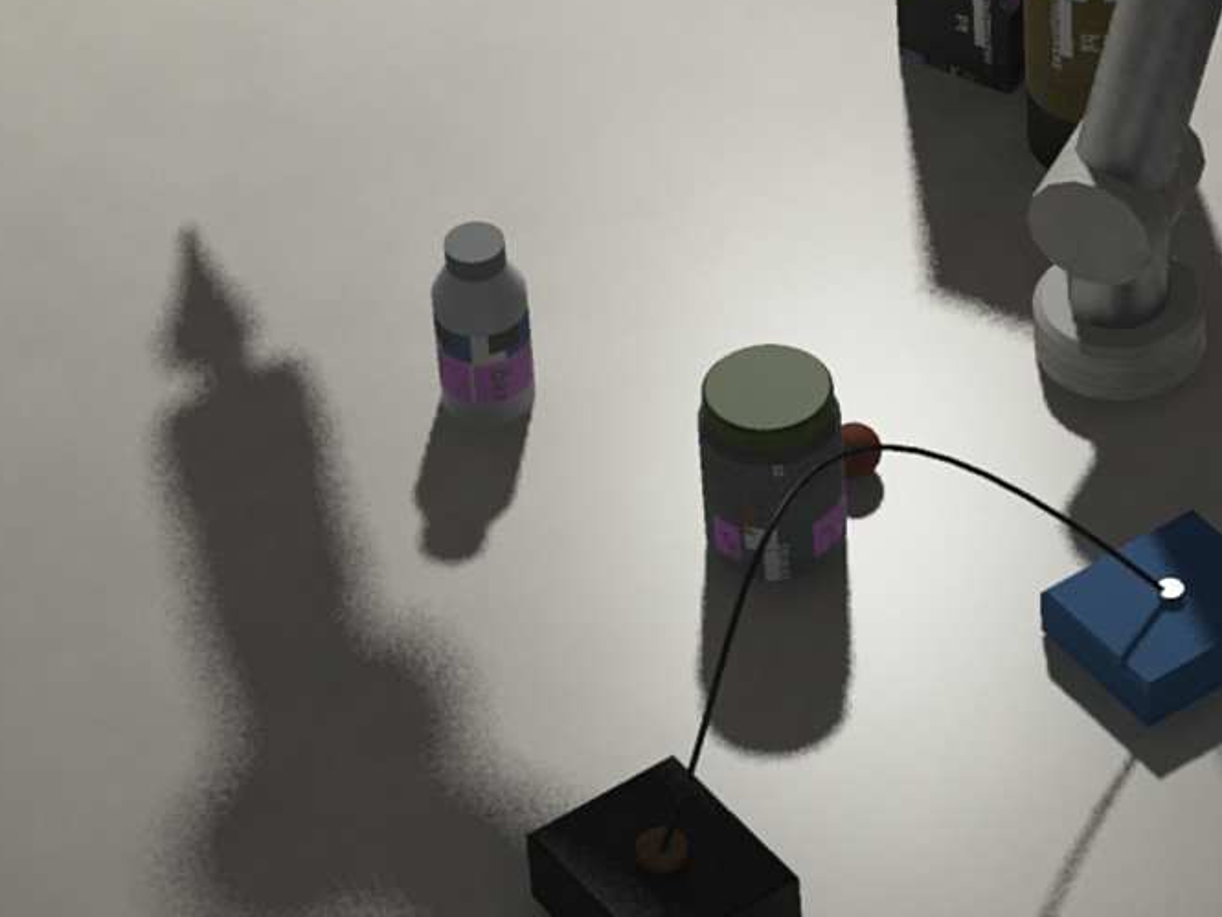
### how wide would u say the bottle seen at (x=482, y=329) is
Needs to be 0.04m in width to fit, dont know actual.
roughly 0.05m

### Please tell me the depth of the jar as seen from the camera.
roughly 3.52m

